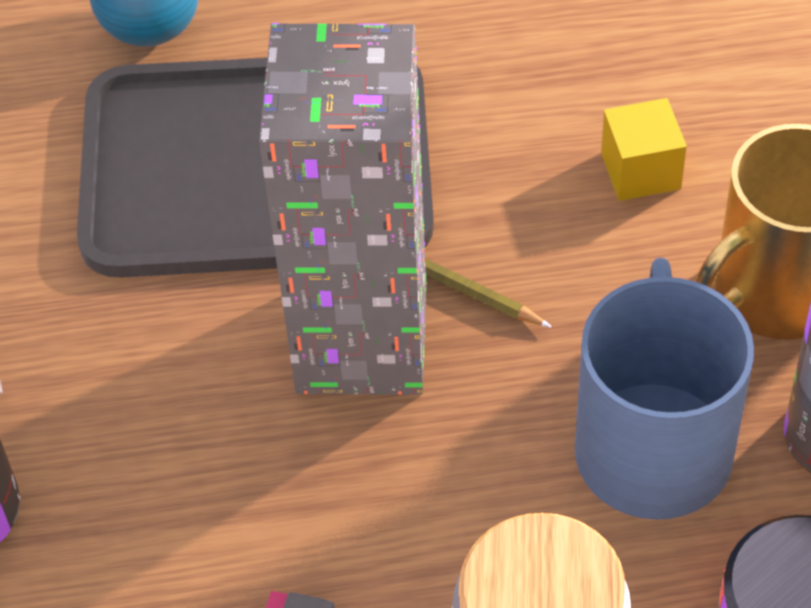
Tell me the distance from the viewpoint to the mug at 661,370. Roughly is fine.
Approx. 1.07 meters
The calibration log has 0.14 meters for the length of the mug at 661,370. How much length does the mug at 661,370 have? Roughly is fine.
0.14 meters
